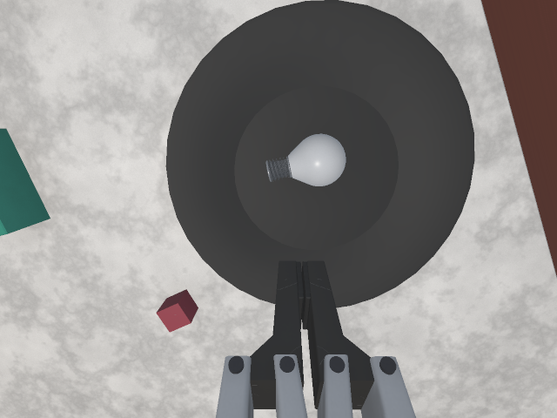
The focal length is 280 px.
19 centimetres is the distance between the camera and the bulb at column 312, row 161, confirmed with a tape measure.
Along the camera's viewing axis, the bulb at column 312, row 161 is 19 centimetres out.
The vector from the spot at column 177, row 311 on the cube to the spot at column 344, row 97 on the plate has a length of 22.8 centimetres.
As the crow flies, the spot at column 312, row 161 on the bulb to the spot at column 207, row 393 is 27.3 centimetres.
